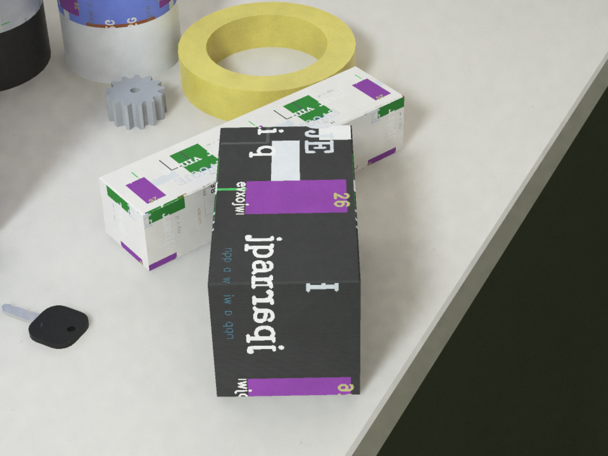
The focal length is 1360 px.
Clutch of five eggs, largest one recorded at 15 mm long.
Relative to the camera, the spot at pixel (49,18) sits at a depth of 931 mm.
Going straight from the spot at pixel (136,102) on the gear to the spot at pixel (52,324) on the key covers 185 mm.
